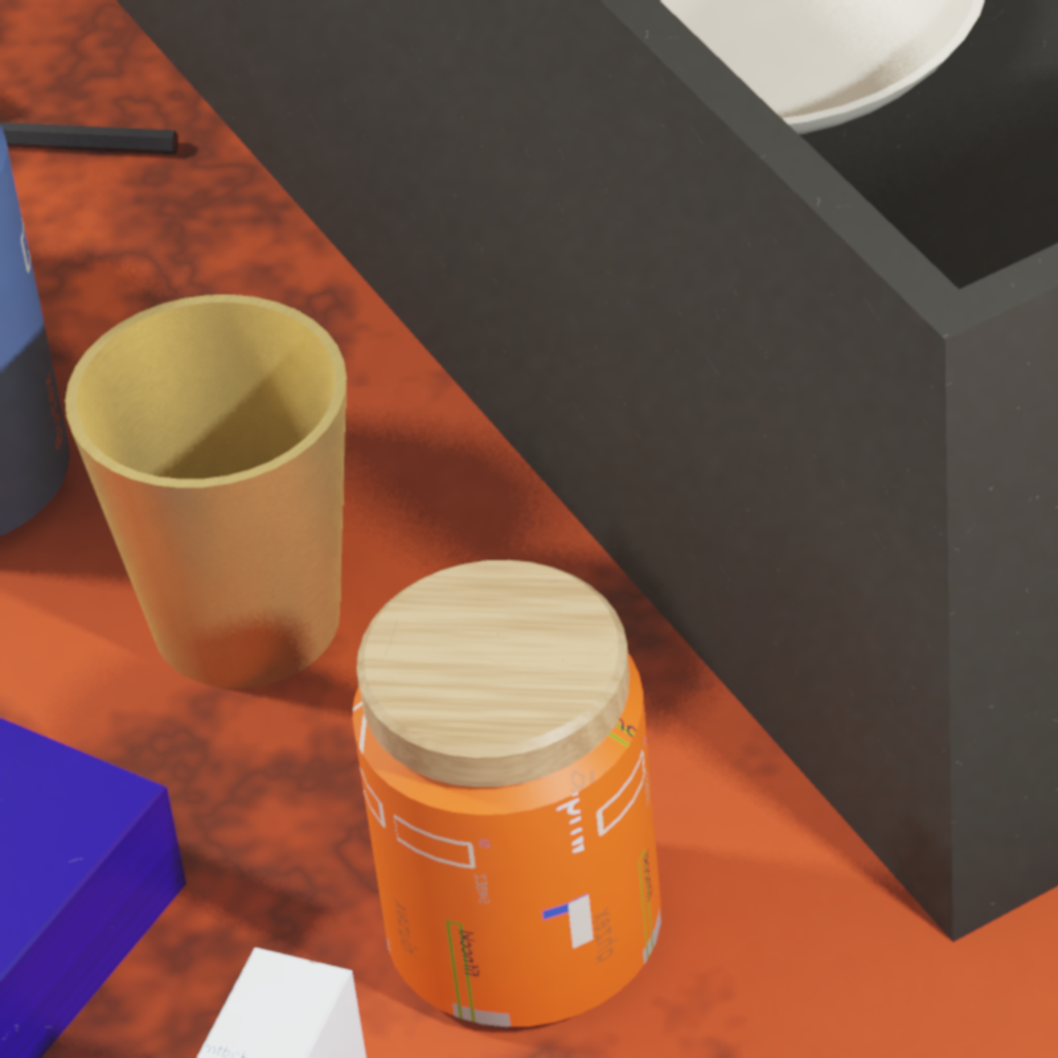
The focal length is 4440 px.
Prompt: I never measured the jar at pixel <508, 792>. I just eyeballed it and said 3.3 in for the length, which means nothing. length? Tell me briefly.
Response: The span of the jar at pixel <508, 792> along its longest direction is 4.9 in.

